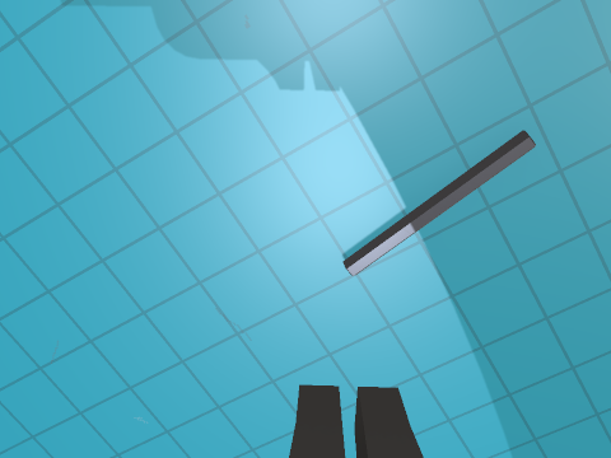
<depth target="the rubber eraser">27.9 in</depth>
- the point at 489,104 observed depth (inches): 7.9
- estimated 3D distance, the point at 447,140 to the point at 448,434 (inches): 4.5
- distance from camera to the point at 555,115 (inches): 8
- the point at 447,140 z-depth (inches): 8.1
